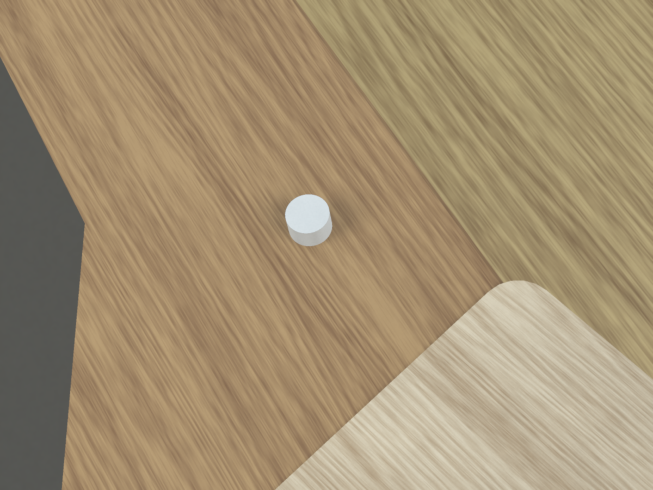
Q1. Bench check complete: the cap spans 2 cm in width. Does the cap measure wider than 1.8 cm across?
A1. yes

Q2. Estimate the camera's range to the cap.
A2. approximately 67.3 cm

